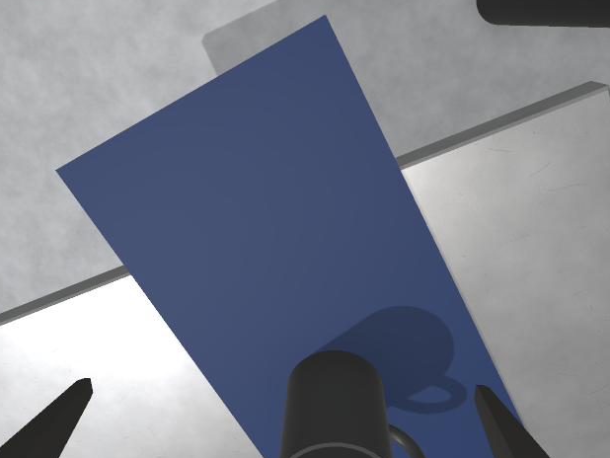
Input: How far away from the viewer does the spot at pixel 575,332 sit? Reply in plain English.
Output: 0.368 metres, roughly.
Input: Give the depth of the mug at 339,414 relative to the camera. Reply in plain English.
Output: Depth: 0.318 metres.
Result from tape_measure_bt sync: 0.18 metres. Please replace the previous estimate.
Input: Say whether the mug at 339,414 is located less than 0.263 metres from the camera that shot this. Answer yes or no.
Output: yes
